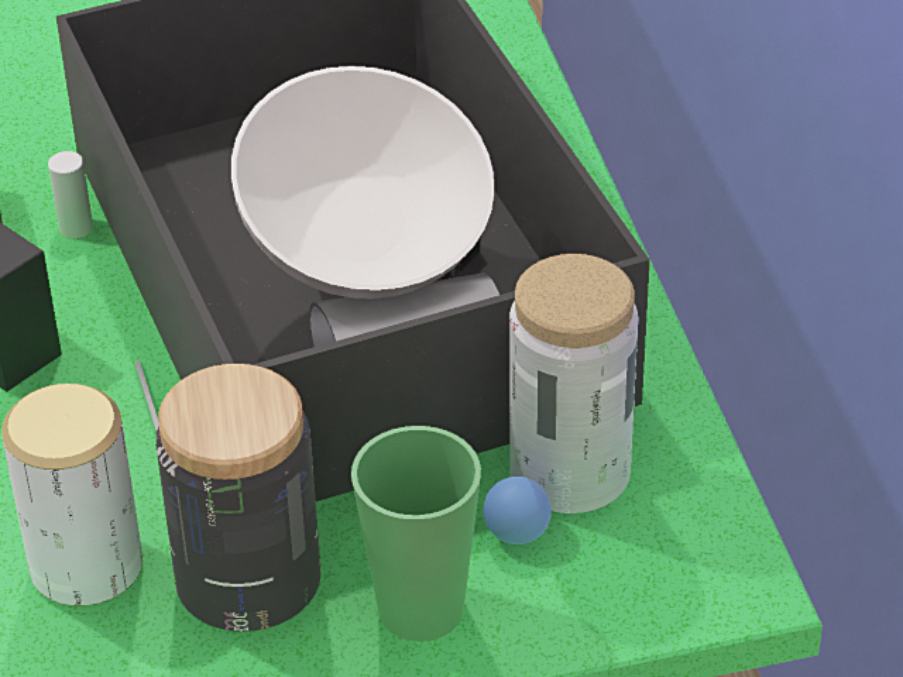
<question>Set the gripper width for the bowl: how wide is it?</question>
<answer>0.16 meters.</answer>
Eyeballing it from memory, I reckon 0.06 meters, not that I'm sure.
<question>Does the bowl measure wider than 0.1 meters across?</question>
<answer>Yep.</answer>
